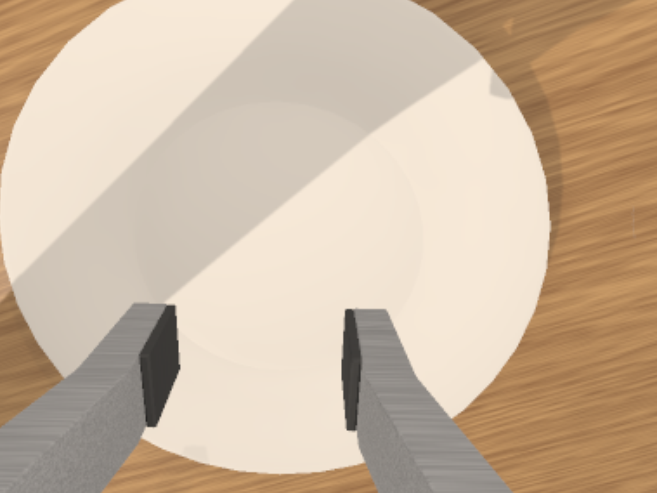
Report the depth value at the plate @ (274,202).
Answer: 23.6 cm
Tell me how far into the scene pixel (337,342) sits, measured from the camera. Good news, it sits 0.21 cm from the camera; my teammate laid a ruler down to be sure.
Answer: About 26.8 cm, going by the photo. Is 0.21 cm a typo?
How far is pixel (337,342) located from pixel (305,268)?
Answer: 4.8 cm
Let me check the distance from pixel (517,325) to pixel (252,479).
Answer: 18.9 cm
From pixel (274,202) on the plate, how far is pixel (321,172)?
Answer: 2.7 cm
